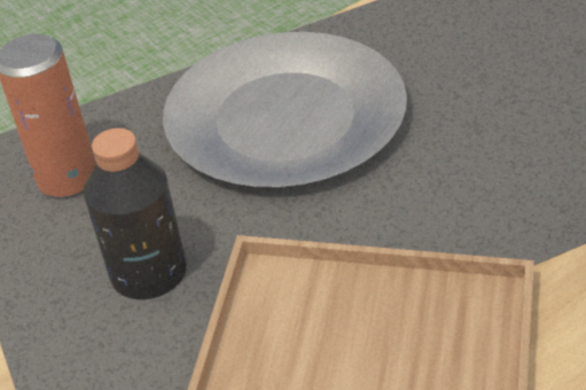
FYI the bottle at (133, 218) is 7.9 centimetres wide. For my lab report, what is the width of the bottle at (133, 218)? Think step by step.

True size ≈ 7.9 cm (from the question)
So the width is 7.9 cm.
